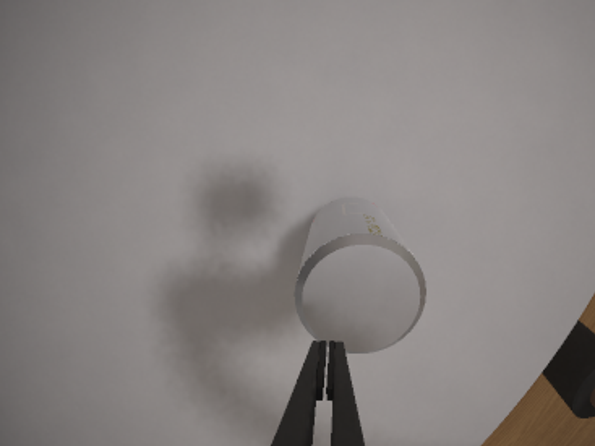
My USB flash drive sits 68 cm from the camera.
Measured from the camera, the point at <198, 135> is 28 cm away.
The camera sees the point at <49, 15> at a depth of 27 cm.
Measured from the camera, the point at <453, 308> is 29 cm away.
